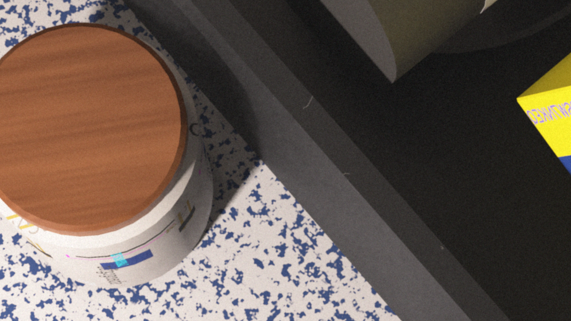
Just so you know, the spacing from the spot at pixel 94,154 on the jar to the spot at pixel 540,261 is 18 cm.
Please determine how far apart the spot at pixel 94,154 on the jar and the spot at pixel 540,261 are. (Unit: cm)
18 cm
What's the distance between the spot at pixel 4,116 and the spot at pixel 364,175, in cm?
~10.5 cm
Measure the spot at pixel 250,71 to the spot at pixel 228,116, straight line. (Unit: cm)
~12.4 cm
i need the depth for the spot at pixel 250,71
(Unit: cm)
~57.3 cm
